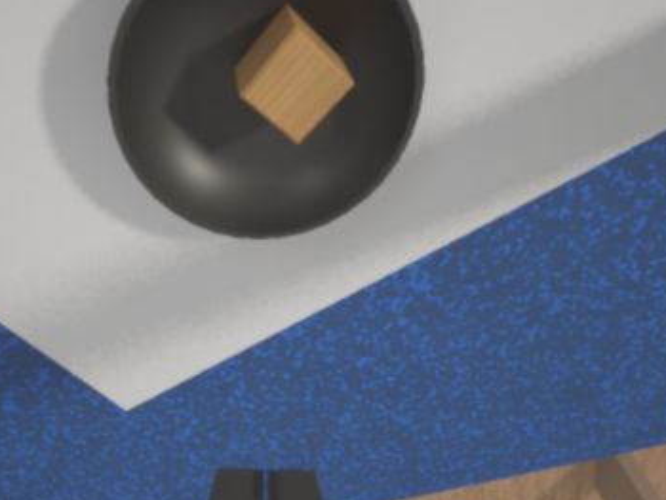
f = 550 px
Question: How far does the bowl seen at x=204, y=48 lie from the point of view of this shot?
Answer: 0.201 m.

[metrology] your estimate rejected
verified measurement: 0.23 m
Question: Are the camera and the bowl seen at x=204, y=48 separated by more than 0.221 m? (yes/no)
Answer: Yes.

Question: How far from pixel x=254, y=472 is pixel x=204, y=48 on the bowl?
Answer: 0.172 m.

